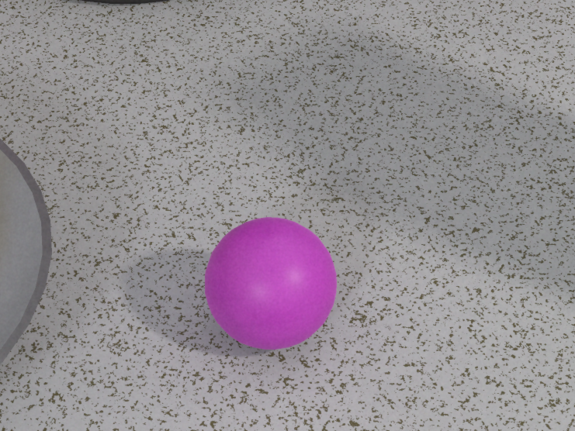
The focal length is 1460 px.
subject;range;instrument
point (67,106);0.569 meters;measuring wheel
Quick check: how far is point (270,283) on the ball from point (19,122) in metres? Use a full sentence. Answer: The straight-line distance between point (270,283) on the ball and point (19,122) is 0.157 meters.
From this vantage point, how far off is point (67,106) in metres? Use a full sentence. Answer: The z-distance from the camera to point (67,106) is 0.569 meters.
